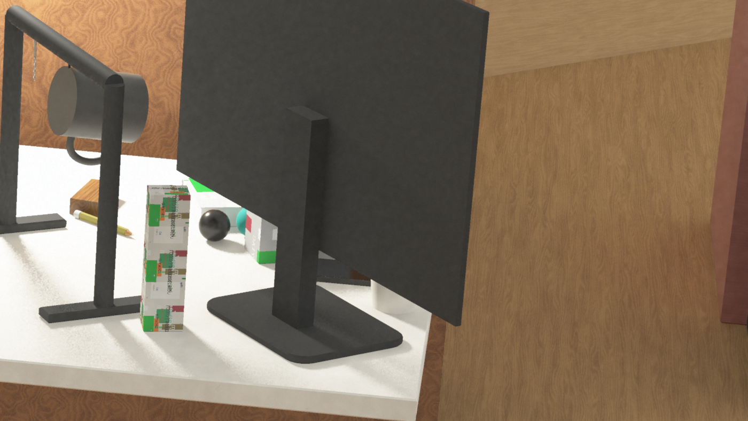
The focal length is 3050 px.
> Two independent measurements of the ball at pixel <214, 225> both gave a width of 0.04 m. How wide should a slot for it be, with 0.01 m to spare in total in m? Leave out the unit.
0.05
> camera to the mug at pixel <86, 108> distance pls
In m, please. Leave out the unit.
3.63
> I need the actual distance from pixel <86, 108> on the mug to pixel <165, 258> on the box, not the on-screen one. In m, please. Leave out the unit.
0.22
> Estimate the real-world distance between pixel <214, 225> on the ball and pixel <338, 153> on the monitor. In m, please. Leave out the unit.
0.39
